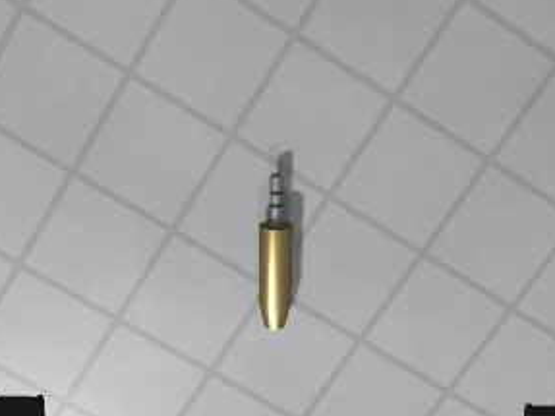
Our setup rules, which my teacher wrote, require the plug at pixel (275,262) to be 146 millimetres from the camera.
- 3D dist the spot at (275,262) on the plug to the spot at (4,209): 75 millimetres
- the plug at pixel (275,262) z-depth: 177 millimetres
